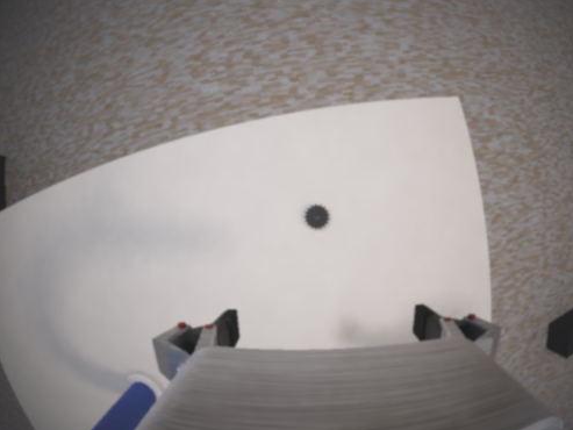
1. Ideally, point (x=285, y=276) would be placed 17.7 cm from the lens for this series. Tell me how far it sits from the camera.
44.2 cm.
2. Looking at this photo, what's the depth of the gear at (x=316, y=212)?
42.8 cm.
